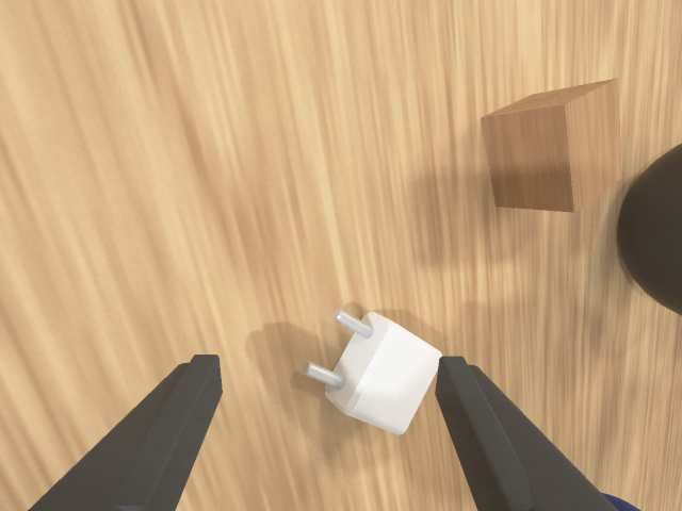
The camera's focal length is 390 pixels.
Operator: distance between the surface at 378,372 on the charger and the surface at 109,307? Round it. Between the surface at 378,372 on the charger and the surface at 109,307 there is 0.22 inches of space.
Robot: Roughly 3 inches. The 0.22 inches figure must have the wrong number or unit.
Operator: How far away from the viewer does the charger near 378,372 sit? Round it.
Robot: 5 inches
